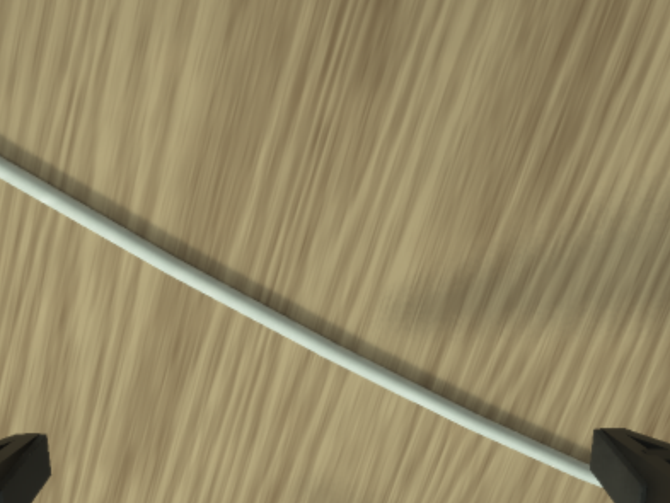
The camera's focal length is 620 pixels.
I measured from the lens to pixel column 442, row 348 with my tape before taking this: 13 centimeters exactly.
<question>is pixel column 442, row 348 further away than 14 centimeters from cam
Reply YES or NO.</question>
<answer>NO</answer>
